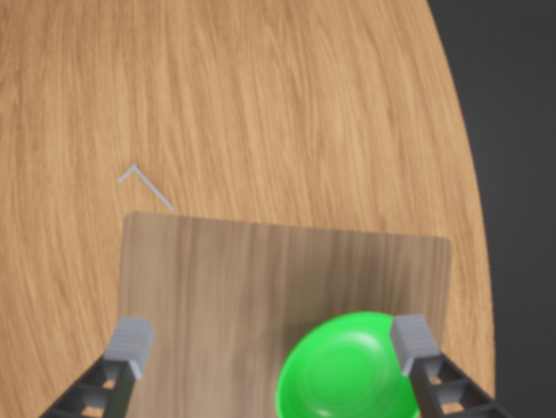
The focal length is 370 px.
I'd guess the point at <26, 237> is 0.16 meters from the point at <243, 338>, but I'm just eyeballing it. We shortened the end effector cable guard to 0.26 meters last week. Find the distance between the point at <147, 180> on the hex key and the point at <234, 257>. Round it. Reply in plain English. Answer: Going straight from the point at <147, 180> on the hex key to the point at <234, 257> covers 0.1 meters.
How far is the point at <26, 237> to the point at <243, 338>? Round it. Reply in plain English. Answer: The segment joining the point at <26, 237> and the point at <243, 338> has a length of 0.22 meters.
